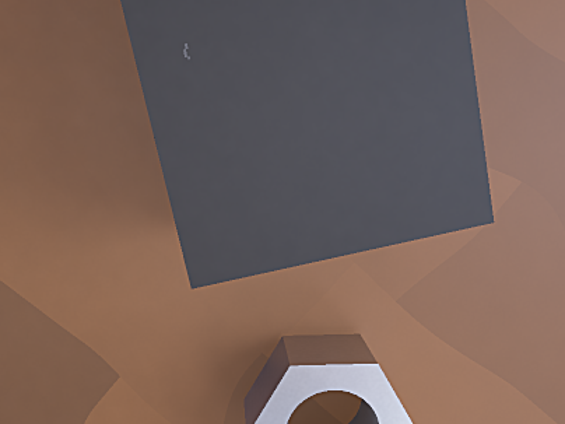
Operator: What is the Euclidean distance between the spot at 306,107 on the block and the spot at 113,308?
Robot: around 7.5 centimeters
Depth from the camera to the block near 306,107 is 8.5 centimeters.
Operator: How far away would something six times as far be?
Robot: 51 centimeters
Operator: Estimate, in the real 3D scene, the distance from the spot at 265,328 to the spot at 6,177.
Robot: around 6.7 centimeters
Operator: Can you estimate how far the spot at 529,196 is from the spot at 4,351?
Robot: around 12.7 centimeters
